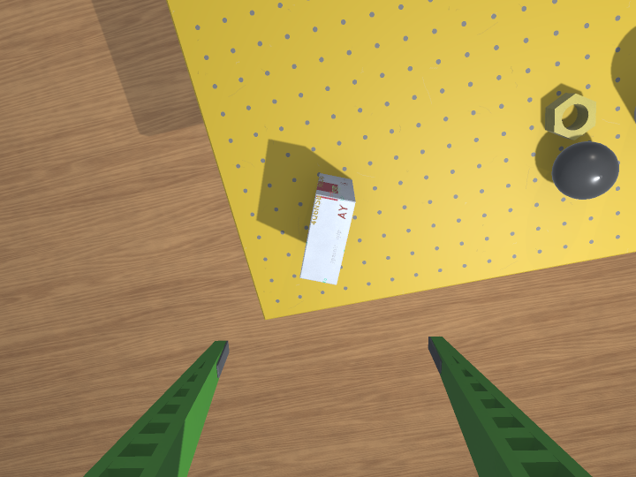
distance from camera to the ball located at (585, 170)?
Approx. 40.4 centimeters
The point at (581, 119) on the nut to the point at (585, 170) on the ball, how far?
Approx. 6.1 centimeters
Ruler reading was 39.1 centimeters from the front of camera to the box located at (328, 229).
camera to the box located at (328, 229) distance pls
39.1 centimeters
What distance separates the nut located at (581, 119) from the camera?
Approx. 42.9 centimeters
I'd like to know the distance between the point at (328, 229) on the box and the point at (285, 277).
Approx. 14.1 centimeters
